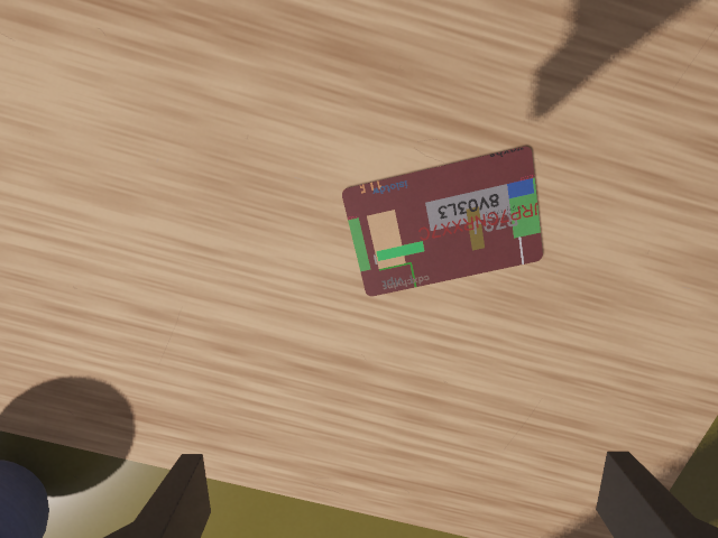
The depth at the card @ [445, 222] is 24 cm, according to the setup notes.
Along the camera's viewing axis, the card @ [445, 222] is 24 cm out.
